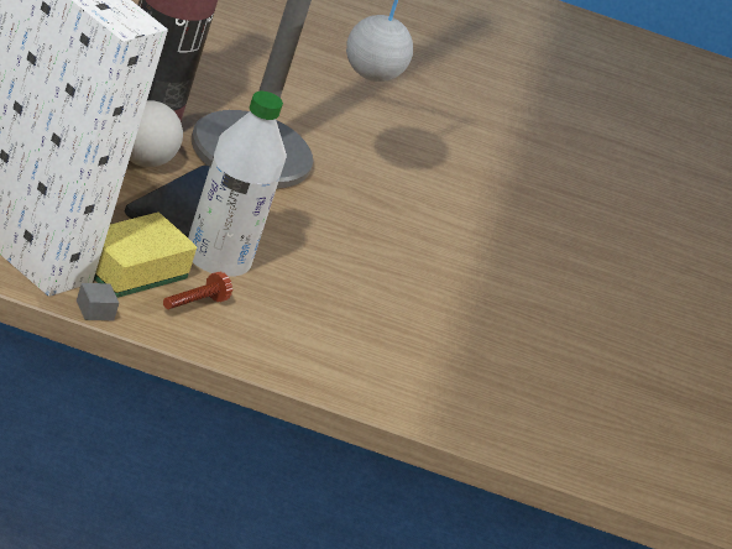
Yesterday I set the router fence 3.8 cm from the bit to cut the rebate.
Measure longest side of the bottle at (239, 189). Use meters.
0.19 m
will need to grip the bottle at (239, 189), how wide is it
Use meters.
0.07 m
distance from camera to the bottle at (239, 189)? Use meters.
3.91 m
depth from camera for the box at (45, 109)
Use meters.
3.8 m
